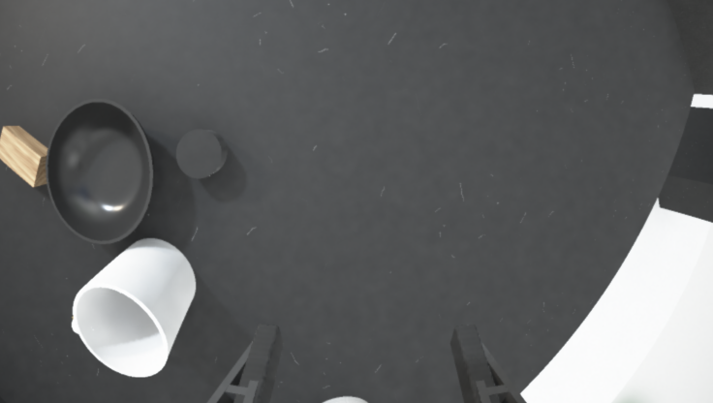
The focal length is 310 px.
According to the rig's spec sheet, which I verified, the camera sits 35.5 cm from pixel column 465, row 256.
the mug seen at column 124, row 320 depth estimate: 23.1 cm
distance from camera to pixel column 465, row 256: 35.5 cm
